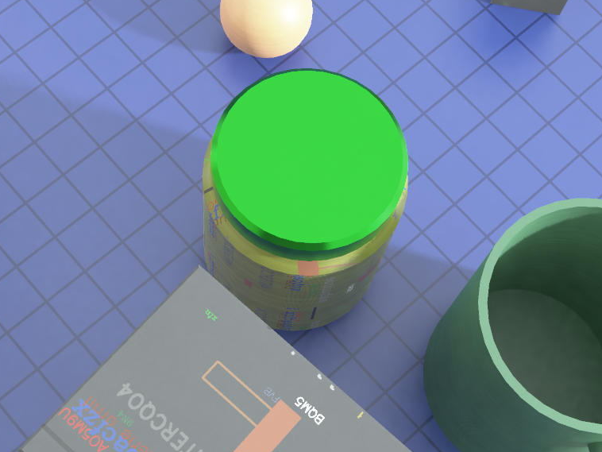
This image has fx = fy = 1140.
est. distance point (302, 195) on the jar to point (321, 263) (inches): 1
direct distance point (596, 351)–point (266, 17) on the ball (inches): 7.6
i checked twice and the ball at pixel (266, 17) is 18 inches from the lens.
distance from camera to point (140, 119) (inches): 18.7
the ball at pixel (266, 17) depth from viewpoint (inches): 18
